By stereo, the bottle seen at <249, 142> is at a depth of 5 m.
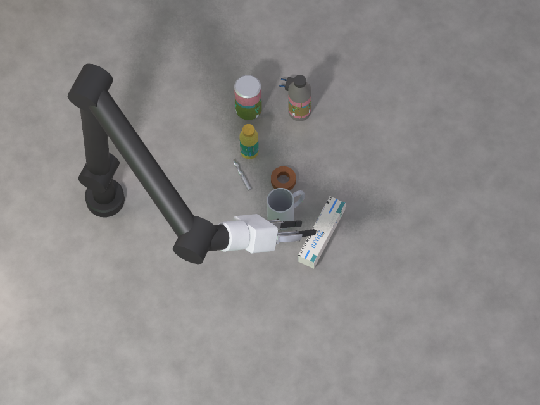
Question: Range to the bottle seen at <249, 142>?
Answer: 5 m

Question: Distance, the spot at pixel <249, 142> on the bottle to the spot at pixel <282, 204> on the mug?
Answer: 0.2 m

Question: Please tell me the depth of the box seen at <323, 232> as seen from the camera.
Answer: 4.94 m

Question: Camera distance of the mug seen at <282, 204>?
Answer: 5.01 m

